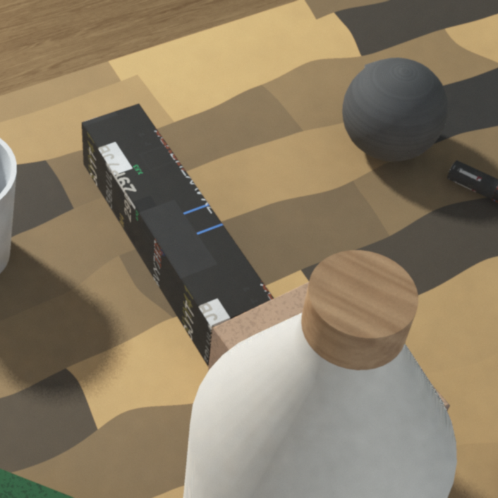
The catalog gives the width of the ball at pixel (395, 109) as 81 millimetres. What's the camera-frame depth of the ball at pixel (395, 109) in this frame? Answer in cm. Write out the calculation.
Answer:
True size = 8.1 cm (your figure)
Edge pixels: (357, 147), (432, 72)
Size in pixels = sqrt((432 - 357)^2 + (147 - 72)^2) = 106 px
Focal length ≈ 1070 px
Distance from the camera = focal length * true size / size in pixels = 1070 * 8.1 / 106 = 81.8 cm
